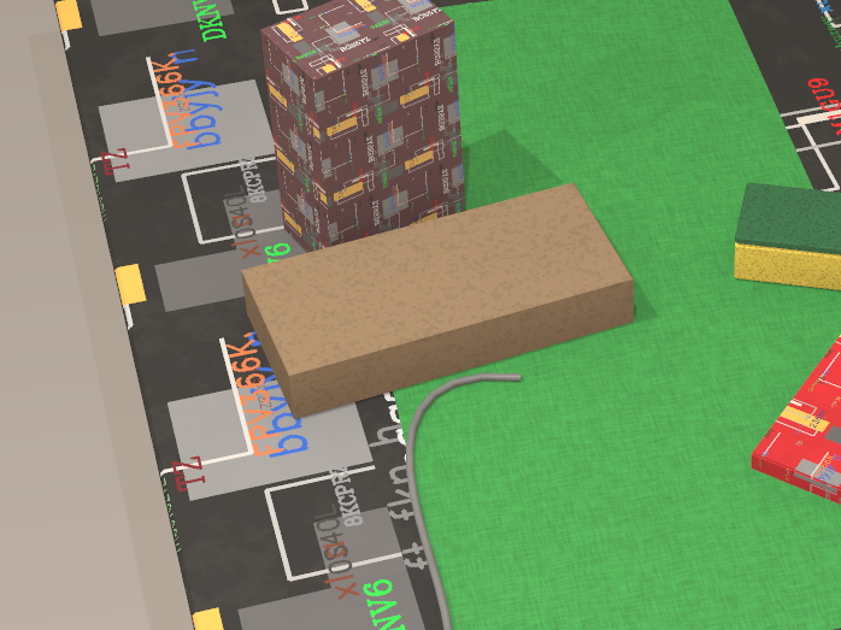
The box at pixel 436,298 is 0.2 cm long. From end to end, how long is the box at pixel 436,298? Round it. That 0.2 cm doesn't fit this picture. I'd estimate 0.2 meters.
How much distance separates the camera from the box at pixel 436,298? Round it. Approx. 1.6 meters
